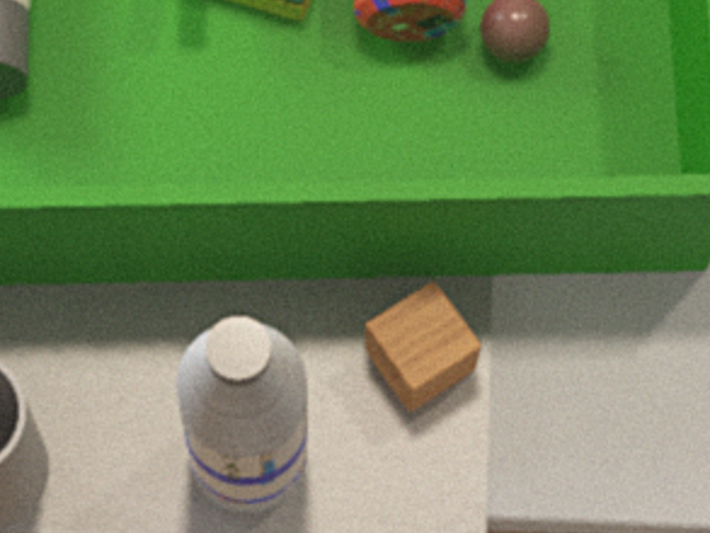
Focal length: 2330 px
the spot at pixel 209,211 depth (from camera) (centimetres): 119.2
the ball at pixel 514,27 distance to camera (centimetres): 130.3
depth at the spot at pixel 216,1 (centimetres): 134.7
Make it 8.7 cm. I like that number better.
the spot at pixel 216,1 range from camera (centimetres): 134.7
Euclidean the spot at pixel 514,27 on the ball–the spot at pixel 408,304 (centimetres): 17.5
